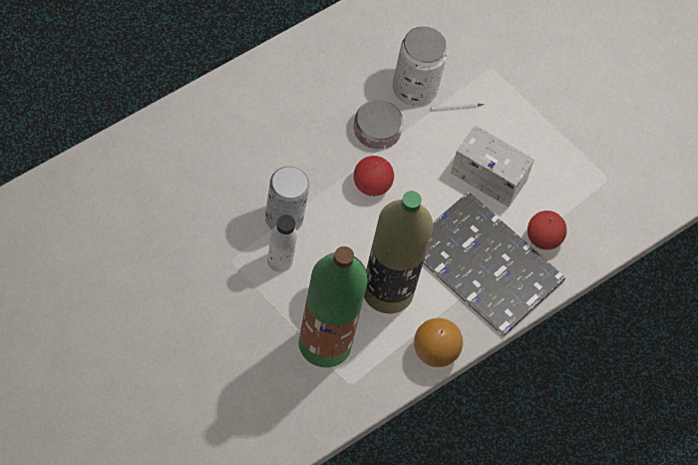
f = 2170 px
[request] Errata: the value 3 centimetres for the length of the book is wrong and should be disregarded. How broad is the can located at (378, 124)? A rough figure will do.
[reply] Probably around 8 centimetres.
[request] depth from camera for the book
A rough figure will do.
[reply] Estimated at 368 centimetres.
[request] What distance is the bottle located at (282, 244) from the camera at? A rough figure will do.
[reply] It's about 355 centimetres away.
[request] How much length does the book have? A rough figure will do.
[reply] around 23 centimetres
